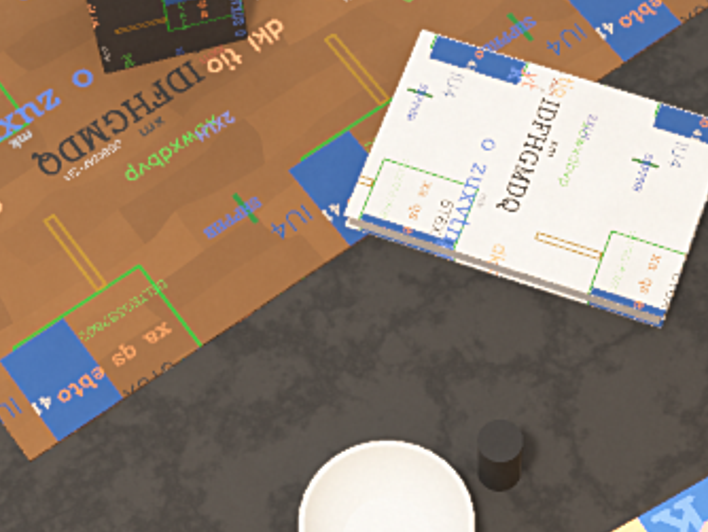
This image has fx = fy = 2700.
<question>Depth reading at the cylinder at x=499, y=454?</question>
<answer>154 cm or so.</answer>
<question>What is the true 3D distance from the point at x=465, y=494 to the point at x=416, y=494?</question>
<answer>About 4 cm.</answer>
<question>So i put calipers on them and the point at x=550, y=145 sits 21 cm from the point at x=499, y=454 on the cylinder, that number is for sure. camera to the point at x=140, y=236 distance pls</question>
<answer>It's 159 cm away.</answer>
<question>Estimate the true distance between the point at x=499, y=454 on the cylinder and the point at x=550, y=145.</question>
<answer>No need to estimate: it's 21 cm.</answer>
